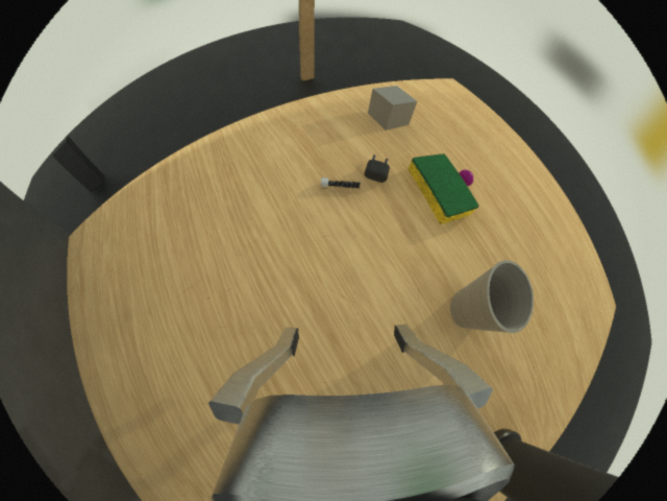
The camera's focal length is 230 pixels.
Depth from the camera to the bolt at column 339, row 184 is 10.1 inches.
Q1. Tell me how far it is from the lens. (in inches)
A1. 10.1 inches.

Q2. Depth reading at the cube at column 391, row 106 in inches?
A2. 10.6 inches.

